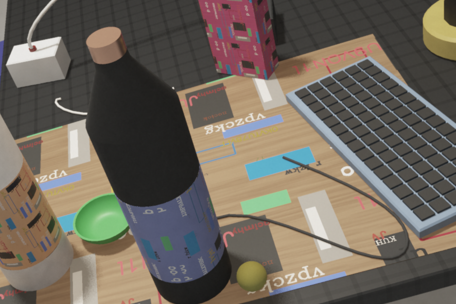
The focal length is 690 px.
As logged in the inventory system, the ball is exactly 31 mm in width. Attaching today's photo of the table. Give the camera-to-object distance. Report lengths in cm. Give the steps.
Physical size: about 3.1 cm (from the question)
Edges: (241, 287), (262, 266)
Apparent size = sqrt((262 - 241)^2 + (287 - 266)^2) = 30 px
Distance = focal length * physical size / apparent size = 690 * 3.1 / 30 = 71.3 cm
